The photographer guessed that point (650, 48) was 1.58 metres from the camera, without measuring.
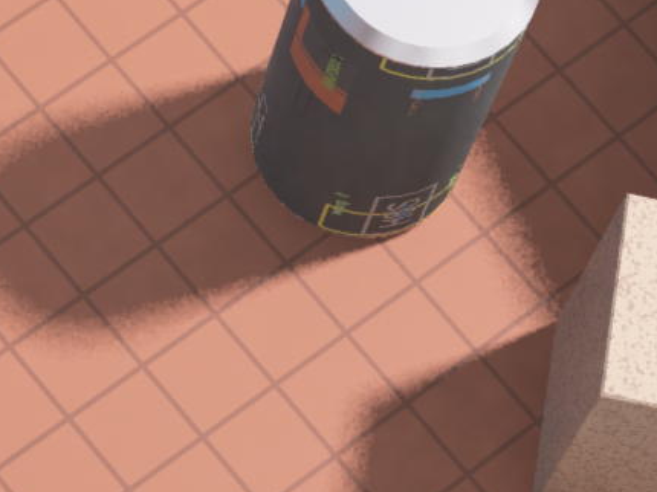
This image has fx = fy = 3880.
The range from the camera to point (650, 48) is 1.22 metres.
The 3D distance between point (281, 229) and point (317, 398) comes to 0.06 metres.
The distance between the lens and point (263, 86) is 1.16 metres.
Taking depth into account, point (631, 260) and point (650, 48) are 0.15 metres apart.
